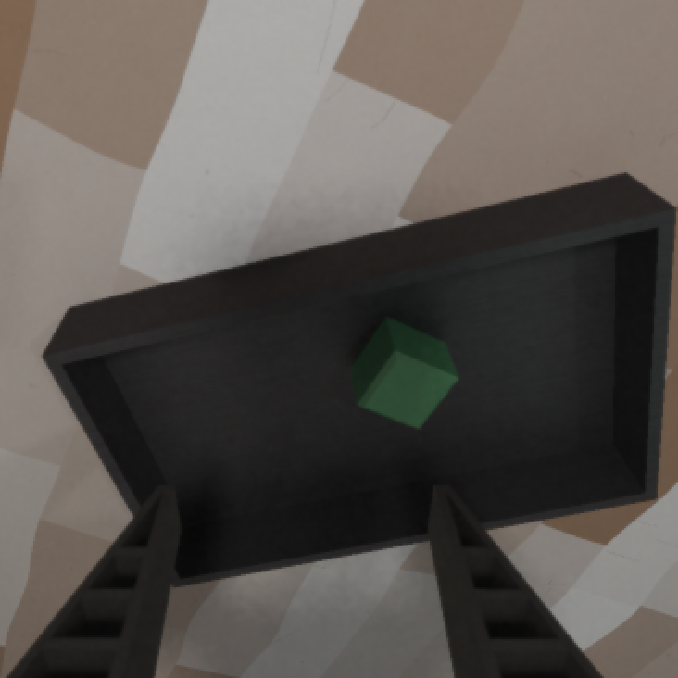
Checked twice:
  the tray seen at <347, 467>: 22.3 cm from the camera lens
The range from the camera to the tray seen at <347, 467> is 22.3 cm.
